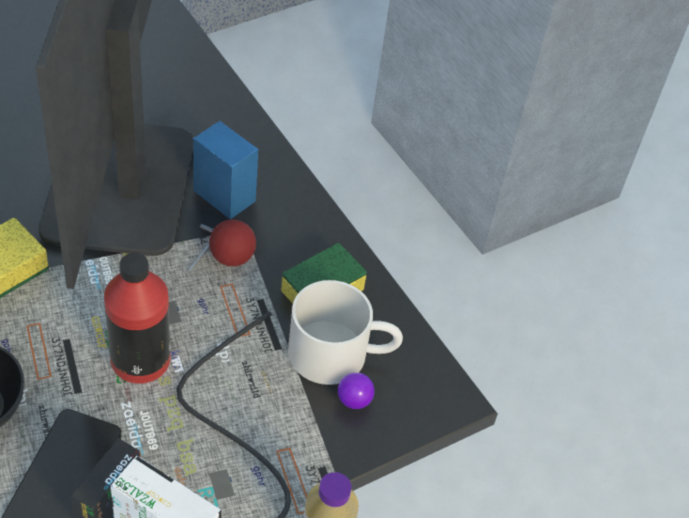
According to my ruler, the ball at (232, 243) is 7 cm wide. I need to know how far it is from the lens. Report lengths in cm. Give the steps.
True size ≈ 7.0 cm (as stated)
Opposite edges: (209, 243), (255, 243)
Size in the image = 255 − 209 = 46 px
Focal length ≈ 1180 px
Depth = focal length × true size / size in the image = 1180 × 7.0 / 46 = 179.6 cm
